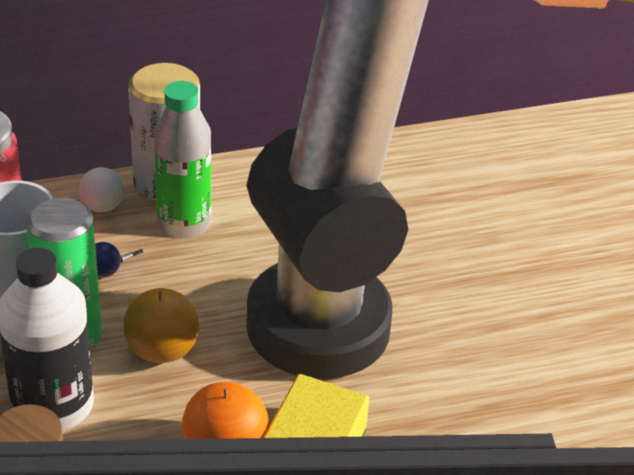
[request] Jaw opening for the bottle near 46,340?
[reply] Around 7 cm, I'd say.
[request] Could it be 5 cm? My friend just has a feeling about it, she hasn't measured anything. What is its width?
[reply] I'd put it at 7 cm.
